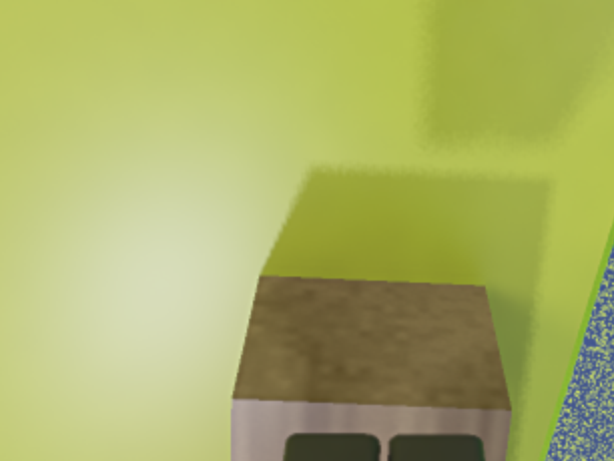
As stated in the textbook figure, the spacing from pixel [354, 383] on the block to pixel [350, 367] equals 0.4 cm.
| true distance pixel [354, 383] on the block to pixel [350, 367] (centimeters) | 0.4 |
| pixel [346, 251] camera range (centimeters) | 16.8 |
